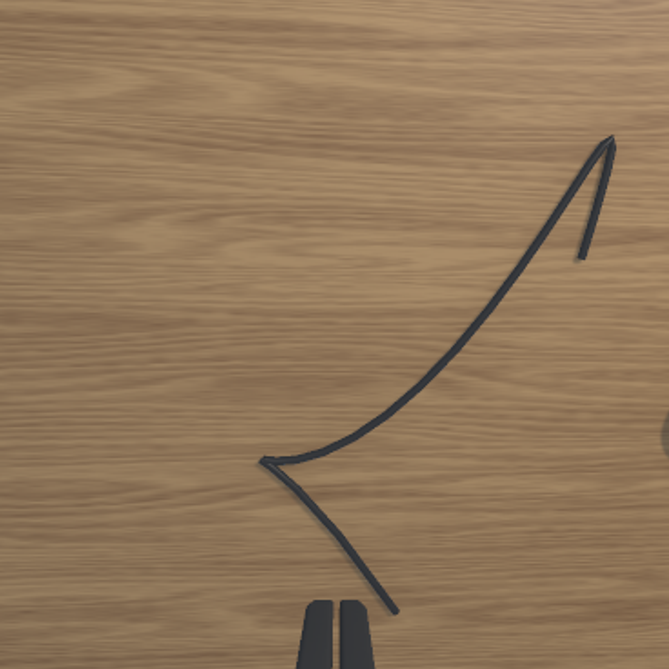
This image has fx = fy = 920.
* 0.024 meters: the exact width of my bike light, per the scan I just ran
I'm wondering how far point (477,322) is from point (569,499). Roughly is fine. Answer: That's roughly 0.09 meters.
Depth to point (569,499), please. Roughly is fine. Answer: Close to 0.39 meters.
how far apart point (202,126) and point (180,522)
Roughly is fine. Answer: They're about 0.16 meters apart.
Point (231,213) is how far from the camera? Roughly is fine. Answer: Roughly 0.35 meters from the viewpoint.
